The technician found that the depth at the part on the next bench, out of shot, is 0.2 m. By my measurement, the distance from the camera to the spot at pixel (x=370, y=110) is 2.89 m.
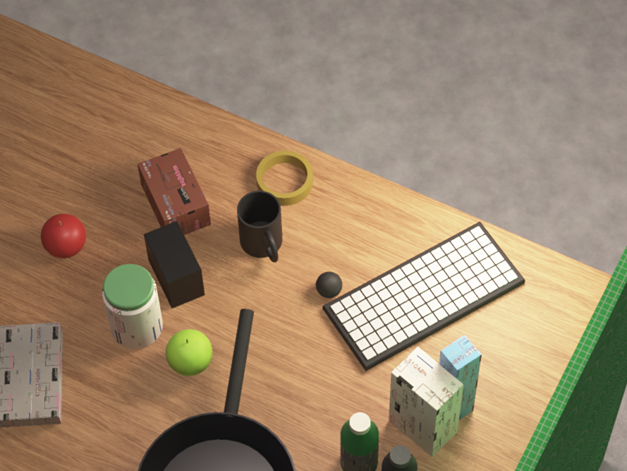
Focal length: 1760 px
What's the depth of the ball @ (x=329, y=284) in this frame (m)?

2.1

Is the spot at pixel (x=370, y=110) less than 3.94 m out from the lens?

Yes.

